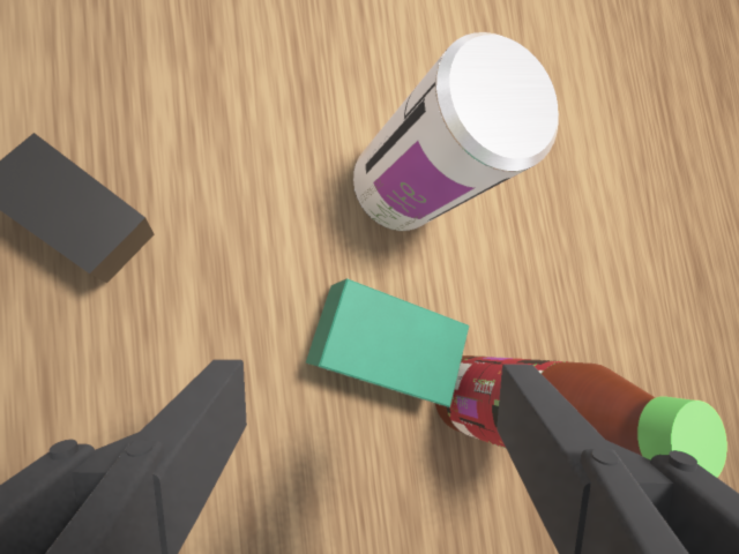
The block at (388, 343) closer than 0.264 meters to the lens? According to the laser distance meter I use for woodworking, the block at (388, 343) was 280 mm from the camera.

Nope.

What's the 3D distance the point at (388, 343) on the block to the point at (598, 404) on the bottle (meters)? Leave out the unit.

0.124

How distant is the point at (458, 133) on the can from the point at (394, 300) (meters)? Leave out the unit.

0.119

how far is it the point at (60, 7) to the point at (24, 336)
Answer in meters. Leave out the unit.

0.21

